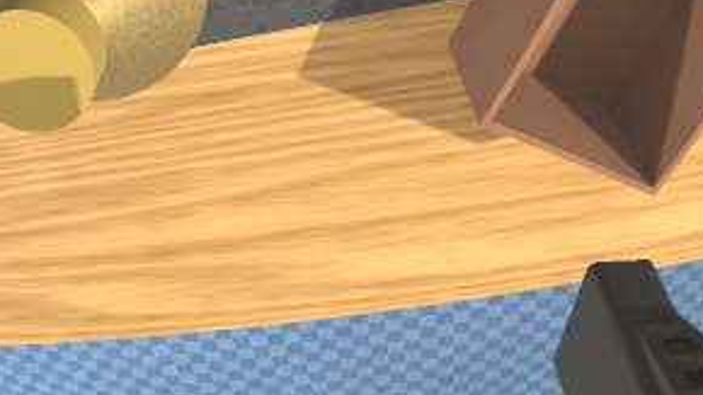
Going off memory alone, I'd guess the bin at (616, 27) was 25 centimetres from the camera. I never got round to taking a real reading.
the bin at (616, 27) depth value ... 32.5 centimetres
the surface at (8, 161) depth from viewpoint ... 34.9 centimetres
